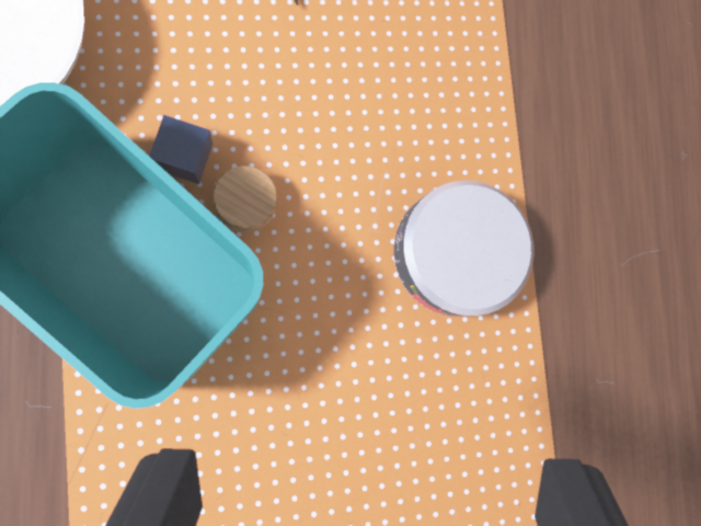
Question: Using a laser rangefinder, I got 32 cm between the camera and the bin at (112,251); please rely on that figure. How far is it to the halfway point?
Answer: 16 cm

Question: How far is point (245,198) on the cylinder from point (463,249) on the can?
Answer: 12.4 cm

